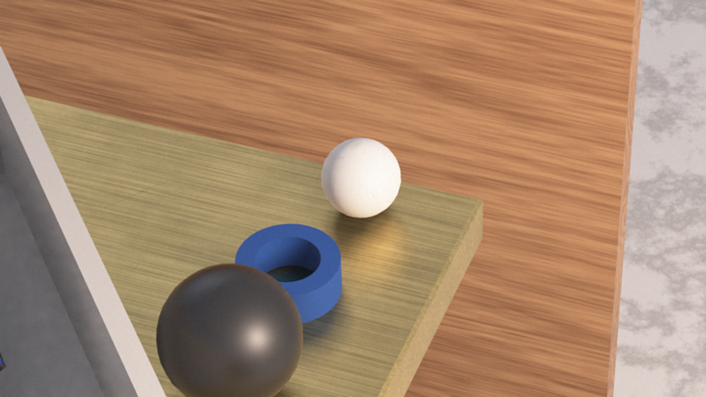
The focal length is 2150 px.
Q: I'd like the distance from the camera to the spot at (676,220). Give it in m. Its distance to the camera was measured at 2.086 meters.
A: 2.086 meters
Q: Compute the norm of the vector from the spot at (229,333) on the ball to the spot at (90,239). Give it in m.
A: 0.082 meters
